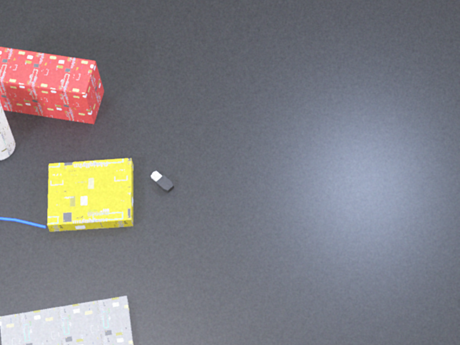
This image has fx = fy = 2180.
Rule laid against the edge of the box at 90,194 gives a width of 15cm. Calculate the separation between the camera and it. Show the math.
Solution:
Real span: about 15.0 cm, as given
Opposite edges: (49, 197), (133, 192)
Span in pixels = sqrt((133 - 49)^2 + (197 - 192)^2) = 84 px
Distance = focal length * real span / span in pixels = 2180 * 15.0 / 84 = 389.3 cm
